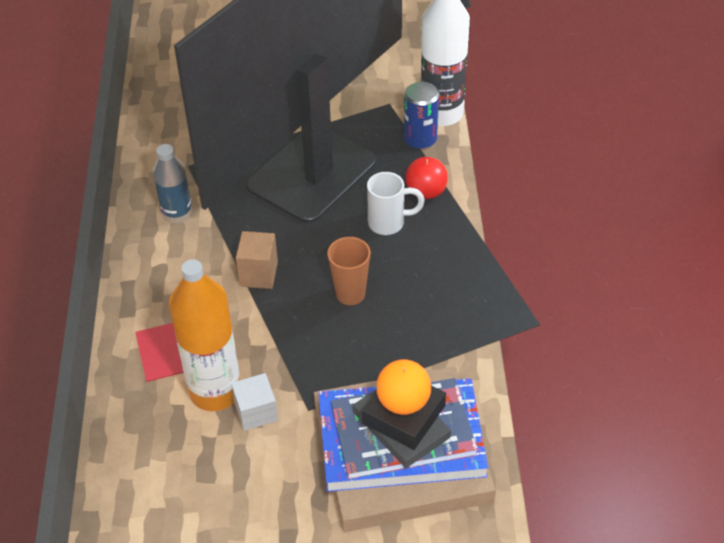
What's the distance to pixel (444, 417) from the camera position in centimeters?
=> 189
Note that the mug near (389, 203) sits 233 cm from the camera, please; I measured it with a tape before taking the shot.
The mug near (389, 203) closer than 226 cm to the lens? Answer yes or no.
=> no
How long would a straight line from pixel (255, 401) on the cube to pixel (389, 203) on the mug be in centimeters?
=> 49
